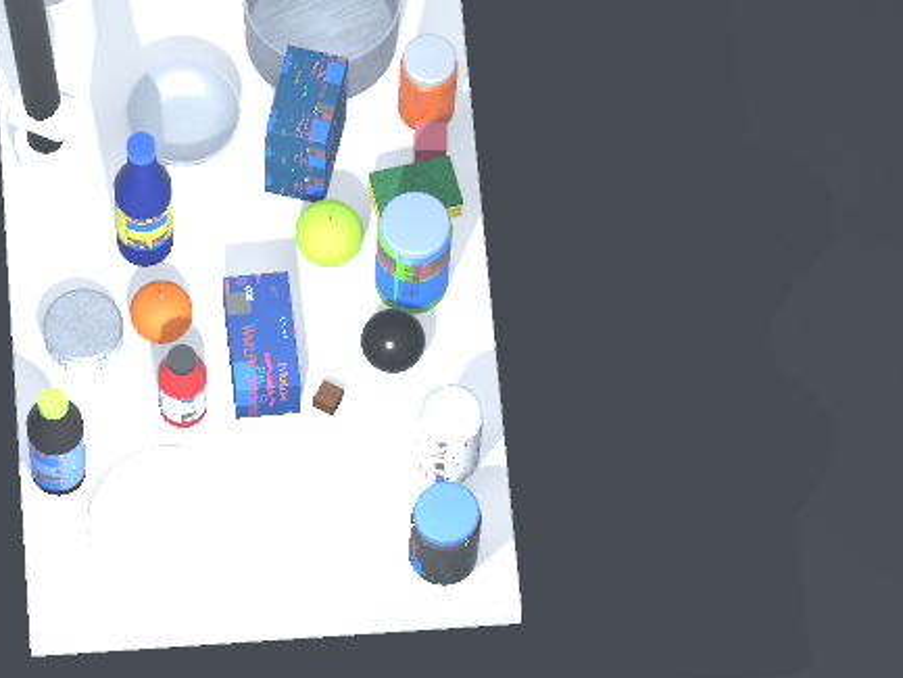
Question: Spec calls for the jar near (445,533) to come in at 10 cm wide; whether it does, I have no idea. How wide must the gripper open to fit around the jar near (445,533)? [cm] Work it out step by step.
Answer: Depth ~ 522.0 cm
Endpoints: (409, 534), (478, 534)
Size in pixels = 478 - 409 = 69 px
Focal length ~ 5130 px
Actual size = depth * size in pixels / focal length = 522.0 * 69 / 5130 = 7.0 cm
